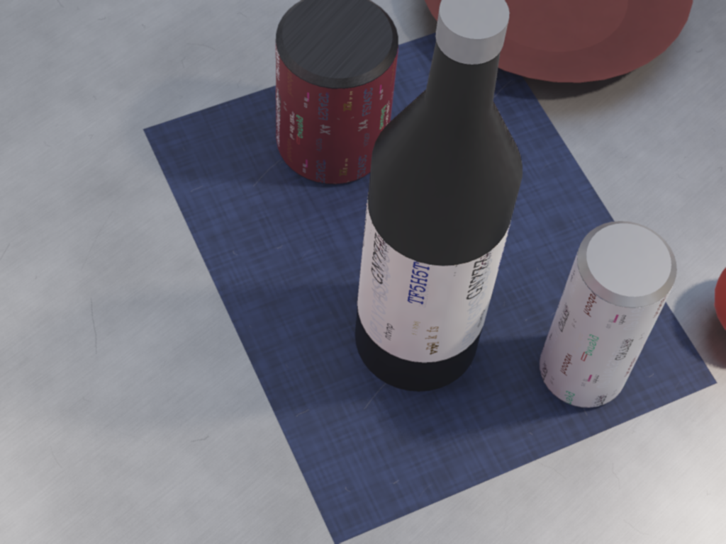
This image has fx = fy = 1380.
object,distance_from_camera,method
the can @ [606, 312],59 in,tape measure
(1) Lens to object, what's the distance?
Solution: 59 in
